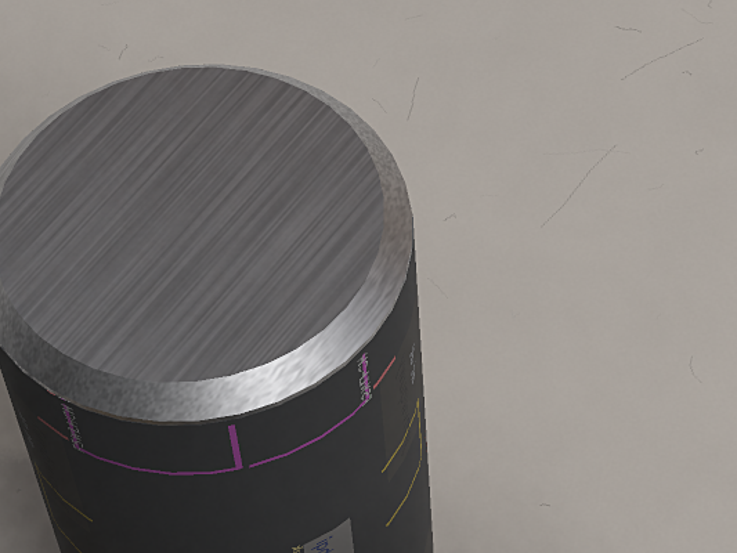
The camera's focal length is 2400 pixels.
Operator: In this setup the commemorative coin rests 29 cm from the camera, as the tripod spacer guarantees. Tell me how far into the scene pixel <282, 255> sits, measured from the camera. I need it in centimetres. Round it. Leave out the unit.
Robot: 35
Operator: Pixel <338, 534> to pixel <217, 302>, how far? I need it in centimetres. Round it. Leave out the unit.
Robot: 5
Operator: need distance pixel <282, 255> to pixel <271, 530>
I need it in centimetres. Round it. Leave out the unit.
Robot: 5
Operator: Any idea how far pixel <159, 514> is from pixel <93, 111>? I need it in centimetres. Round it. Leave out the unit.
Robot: 6
